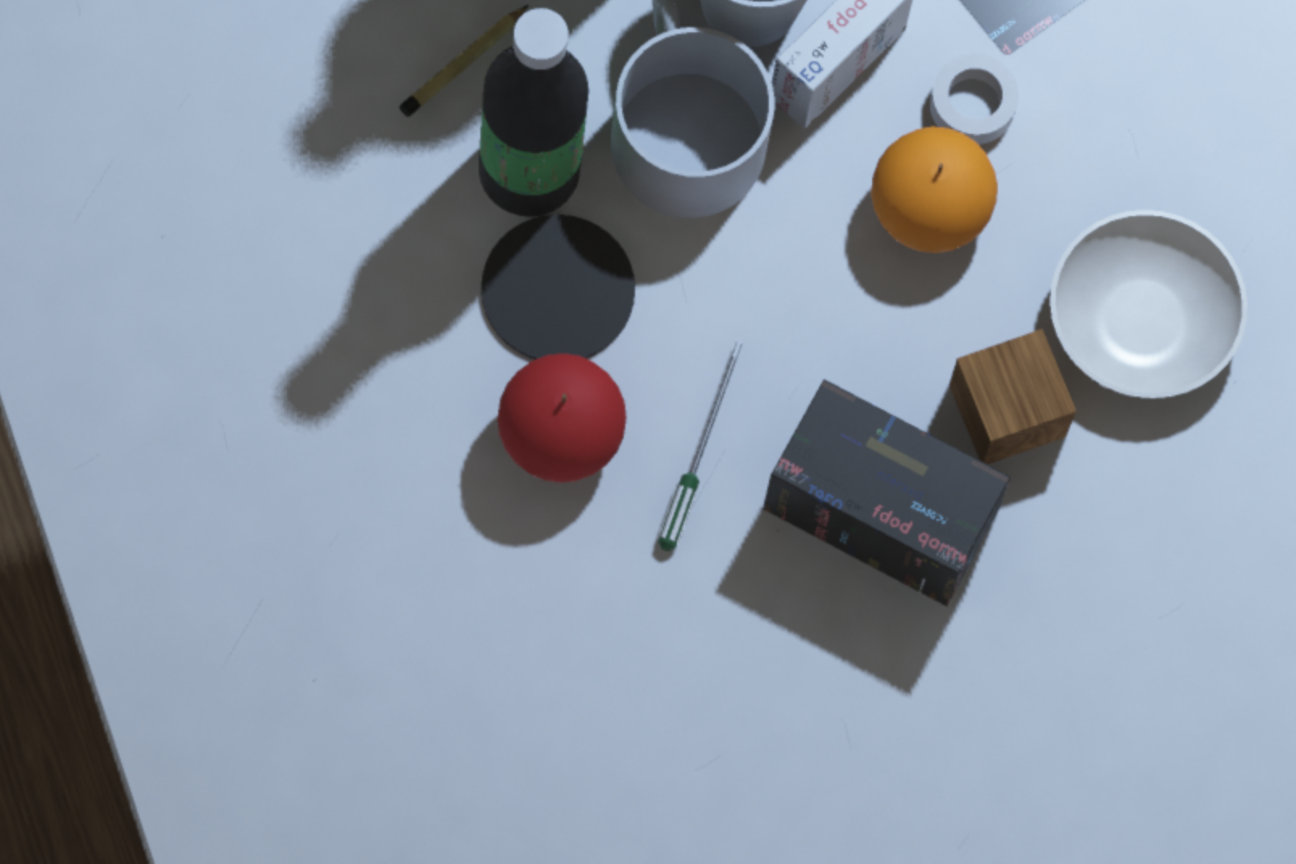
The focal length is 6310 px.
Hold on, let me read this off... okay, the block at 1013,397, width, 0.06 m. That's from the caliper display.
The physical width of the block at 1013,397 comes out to 0.06 m.
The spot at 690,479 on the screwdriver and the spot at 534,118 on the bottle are 0.24 m apart.
